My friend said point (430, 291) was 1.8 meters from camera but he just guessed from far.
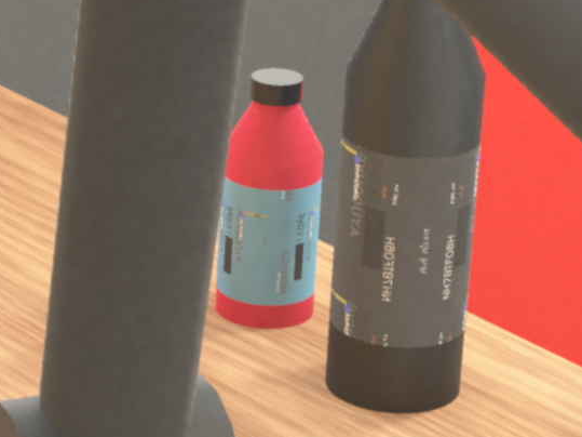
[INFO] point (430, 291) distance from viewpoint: 1.55 meters.
